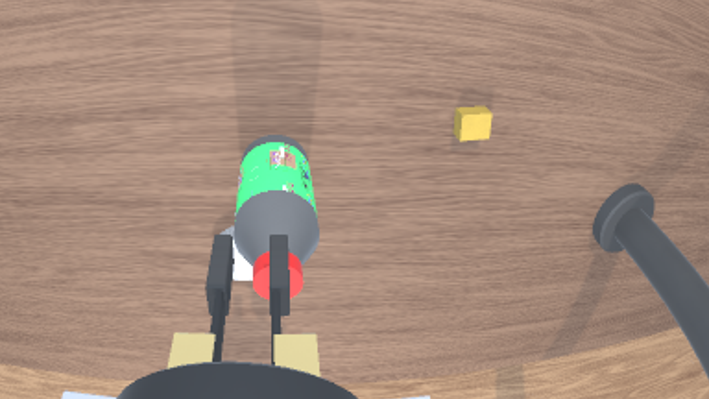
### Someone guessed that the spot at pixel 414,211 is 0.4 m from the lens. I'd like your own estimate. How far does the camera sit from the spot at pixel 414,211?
About 0.427 m.

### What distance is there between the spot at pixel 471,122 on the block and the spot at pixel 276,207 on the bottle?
About 0.187 m.

